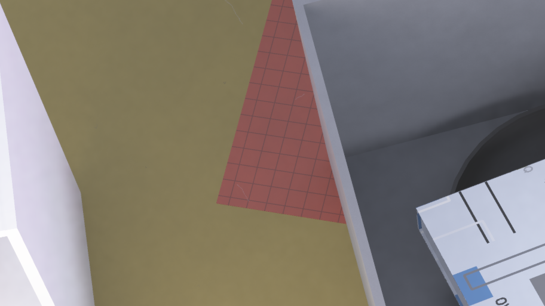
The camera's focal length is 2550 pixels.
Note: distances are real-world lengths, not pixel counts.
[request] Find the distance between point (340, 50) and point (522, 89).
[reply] Approximately 0.17 metres.
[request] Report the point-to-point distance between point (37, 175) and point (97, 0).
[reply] My estimate is 0.32 metres.
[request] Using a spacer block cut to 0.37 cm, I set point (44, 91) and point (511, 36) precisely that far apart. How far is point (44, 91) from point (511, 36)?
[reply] It looks closer to 0.37 metres, so I'd double-check that 0.37 cm.
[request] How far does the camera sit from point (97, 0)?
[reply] The depth is 1.94 metres.
